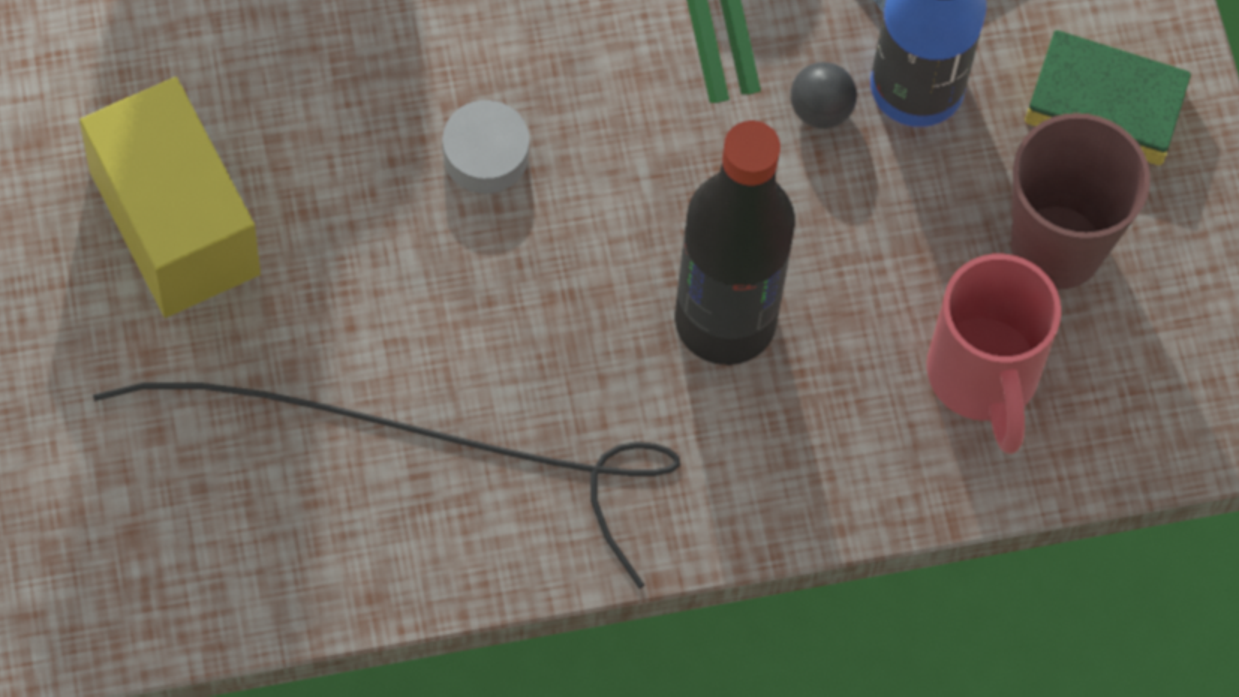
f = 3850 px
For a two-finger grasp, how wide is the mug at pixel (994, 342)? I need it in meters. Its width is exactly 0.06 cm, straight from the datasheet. About 0.06 m, going by the photo. Is 0.06 cm a typo?
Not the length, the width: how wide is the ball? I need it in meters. Around 0.04 m.
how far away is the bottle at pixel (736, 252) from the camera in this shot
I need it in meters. Around 2.09 m.
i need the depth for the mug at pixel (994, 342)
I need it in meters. Around 2.22 m.
